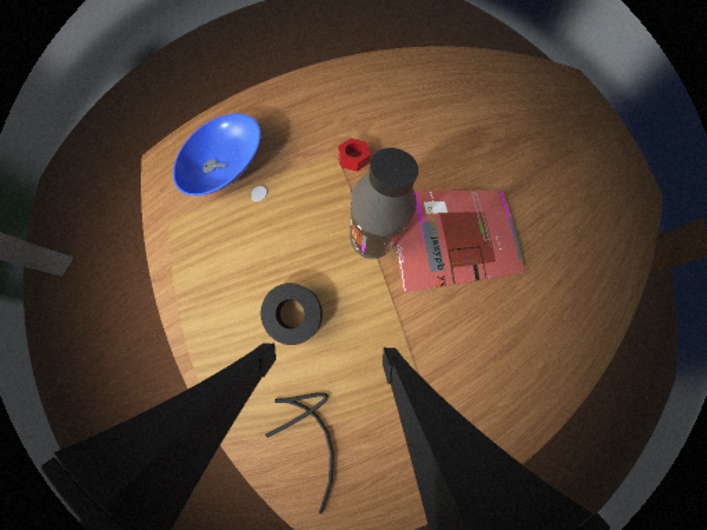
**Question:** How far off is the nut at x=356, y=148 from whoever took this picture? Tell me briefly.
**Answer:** 29.1 cm or so.

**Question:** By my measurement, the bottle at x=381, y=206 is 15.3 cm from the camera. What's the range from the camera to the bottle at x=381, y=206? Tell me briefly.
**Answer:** It's 15.3 cm.

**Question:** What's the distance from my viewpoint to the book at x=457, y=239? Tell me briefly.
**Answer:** That's 26.6 cm.

